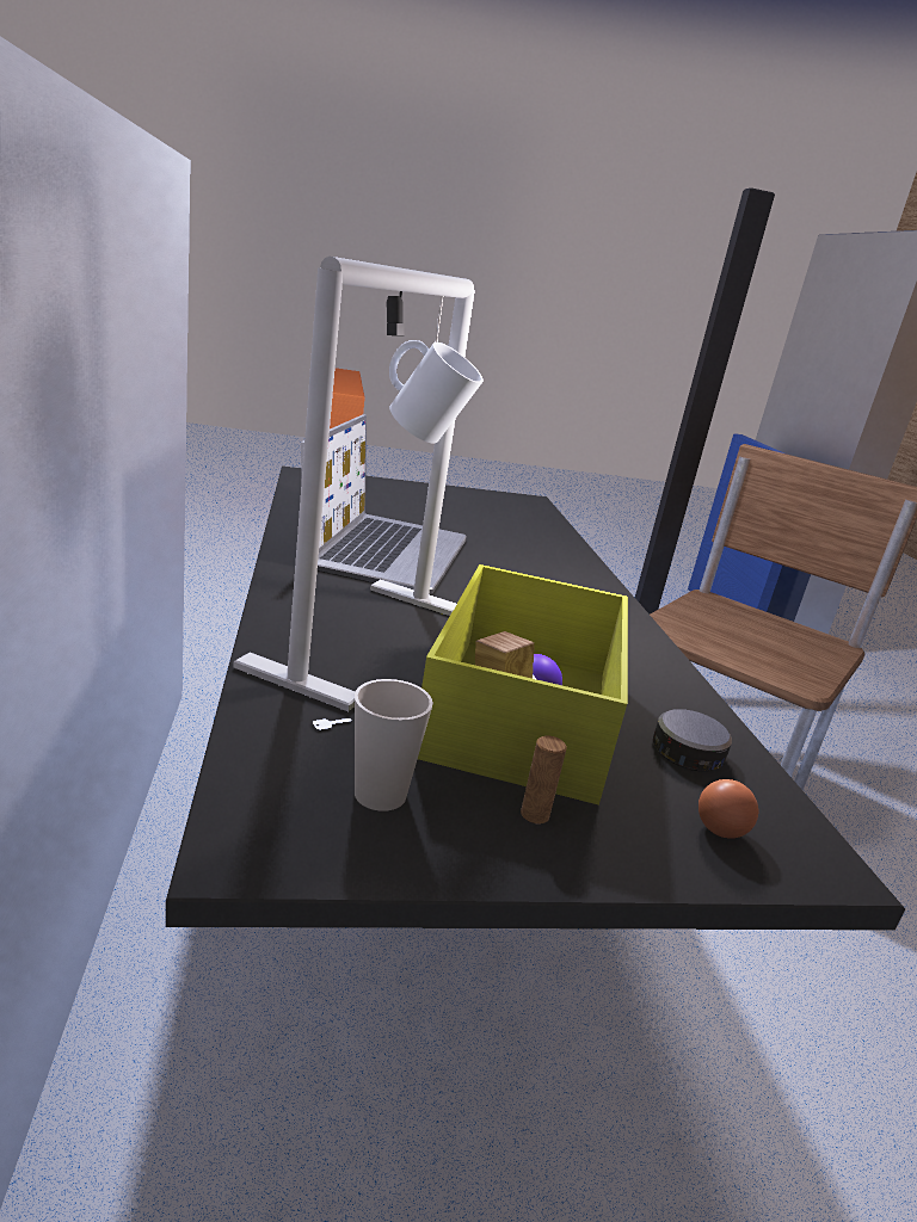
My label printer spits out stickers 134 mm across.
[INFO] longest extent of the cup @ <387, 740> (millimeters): 121
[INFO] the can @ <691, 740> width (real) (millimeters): 81
